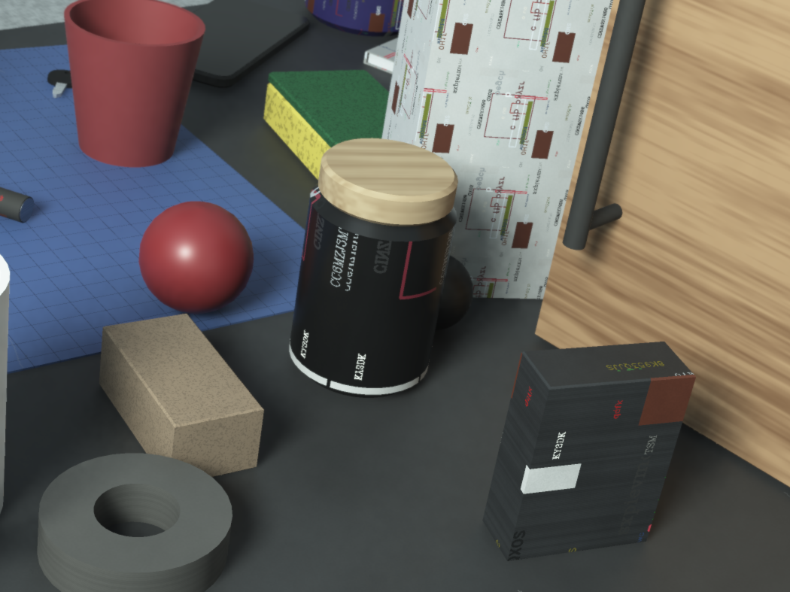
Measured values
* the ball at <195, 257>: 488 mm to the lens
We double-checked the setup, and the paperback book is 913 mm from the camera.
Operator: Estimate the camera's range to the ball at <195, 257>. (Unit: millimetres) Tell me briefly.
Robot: It's 488 mm.
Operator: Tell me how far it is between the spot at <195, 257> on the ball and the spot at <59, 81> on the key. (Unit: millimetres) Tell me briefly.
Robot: Straight line: 210 mm.
